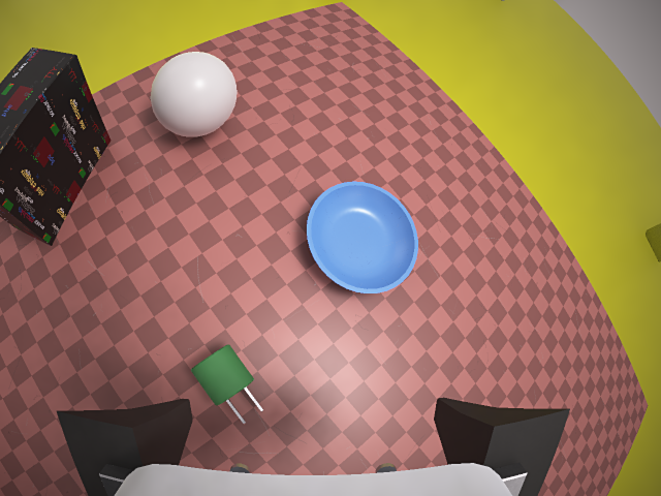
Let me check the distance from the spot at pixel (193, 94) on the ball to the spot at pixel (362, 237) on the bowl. 0.15 meters
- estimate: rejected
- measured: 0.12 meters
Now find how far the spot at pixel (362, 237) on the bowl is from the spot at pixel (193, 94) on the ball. 0.12 meters
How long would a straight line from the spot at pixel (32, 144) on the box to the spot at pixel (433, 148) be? 0.247 meters
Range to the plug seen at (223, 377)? 0.14 meters
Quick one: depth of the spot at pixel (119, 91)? 0.193 meters
